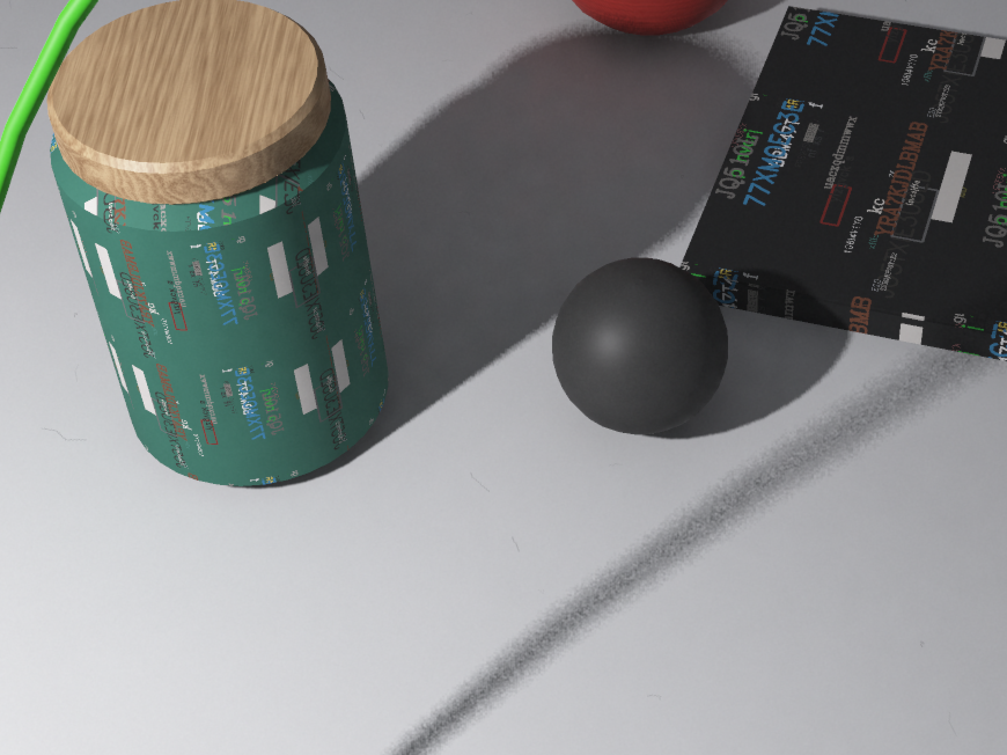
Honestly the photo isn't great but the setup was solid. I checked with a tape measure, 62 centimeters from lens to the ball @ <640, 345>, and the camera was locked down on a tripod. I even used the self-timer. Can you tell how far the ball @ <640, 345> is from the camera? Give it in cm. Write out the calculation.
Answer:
Depth = 62.0 cm (given)
So the depth is 62.0 cm.
